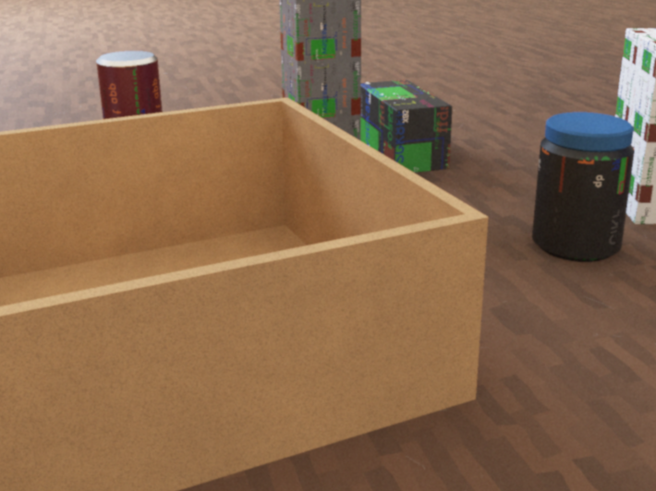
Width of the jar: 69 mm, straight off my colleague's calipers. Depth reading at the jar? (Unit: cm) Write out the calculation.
Actual size = 6.9 cm (given)
Endpoints: (536, 181), (628, 192)
Apparent size = √((628 − 536)² + (192 − 181)²) = 93 px
Focal length ≈ 780 px
Depth = focal length × actual size ÷ apparent size = 780 × 6.9 ÷ 93 = 57.9 cm
